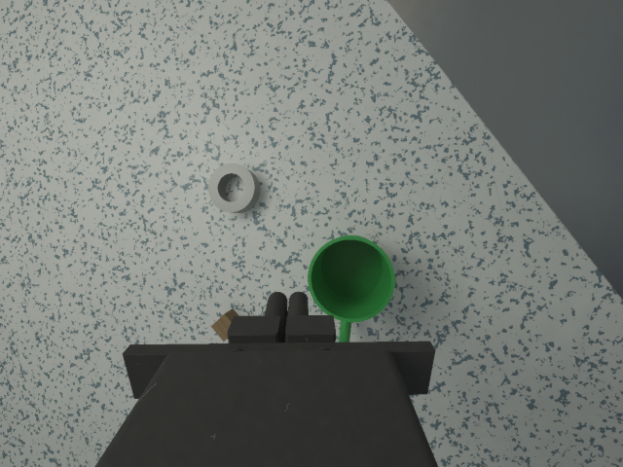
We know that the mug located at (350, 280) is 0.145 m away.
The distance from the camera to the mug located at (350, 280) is 0.145 m.
